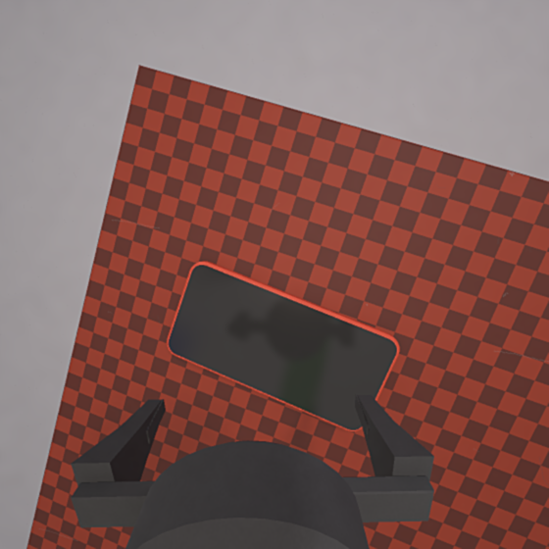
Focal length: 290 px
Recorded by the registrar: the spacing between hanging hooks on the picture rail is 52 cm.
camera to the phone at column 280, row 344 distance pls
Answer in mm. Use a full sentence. The camera depth at the phone at column 280, row 344 is 202 millimeters.
